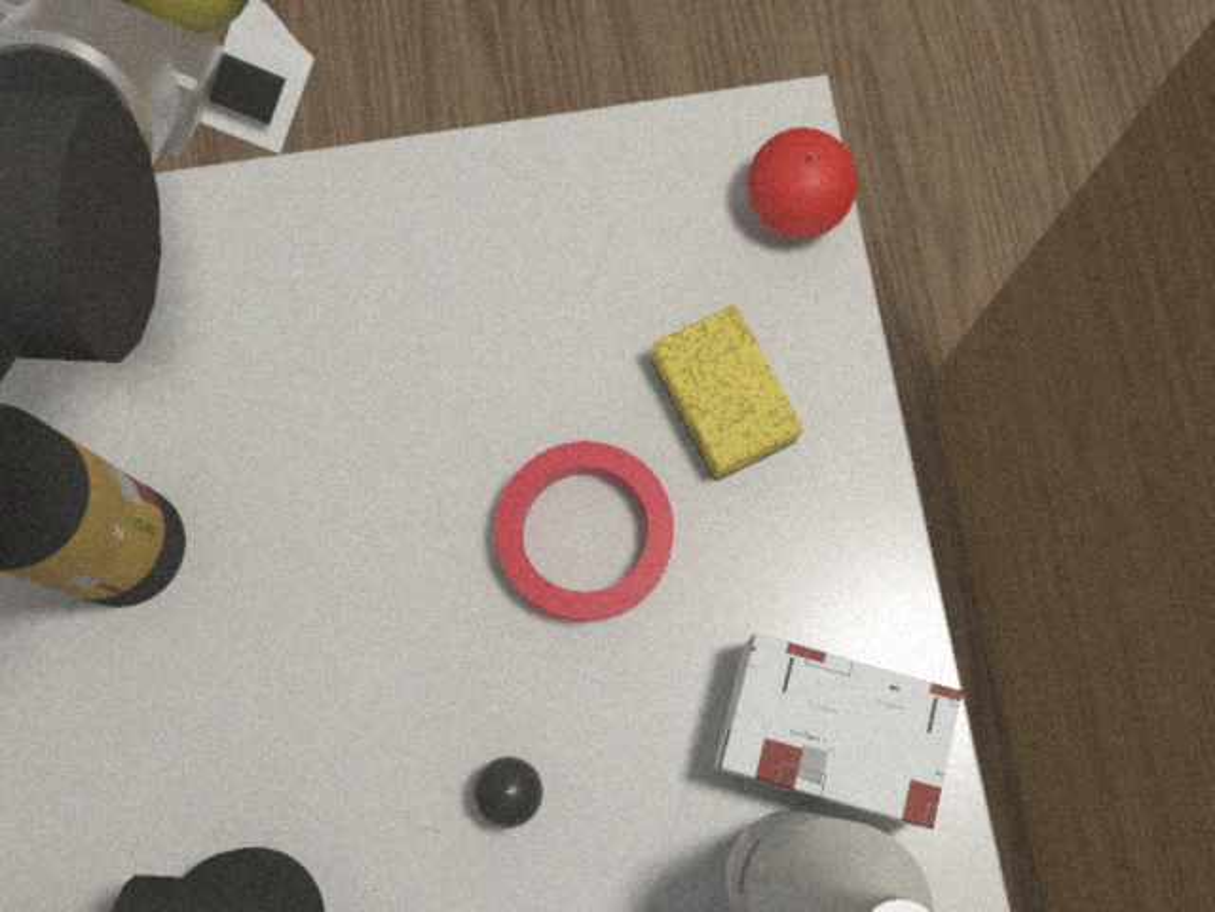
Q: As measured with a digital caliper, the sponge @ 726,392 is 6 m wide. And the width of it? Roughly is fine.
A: 6 m can't be right. It looks like about 6 cm.
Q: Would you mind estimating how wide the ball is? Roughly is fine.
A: 4 cm.
